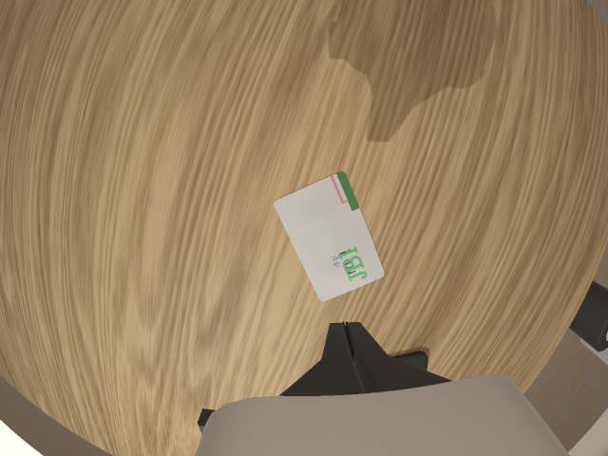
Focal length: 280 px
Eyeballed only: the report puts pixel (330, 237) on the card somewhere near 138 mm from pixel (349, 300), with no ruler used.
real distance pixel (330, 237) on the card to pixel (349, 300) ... 55 mm
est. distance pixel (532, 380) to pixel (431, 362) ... 198 mm
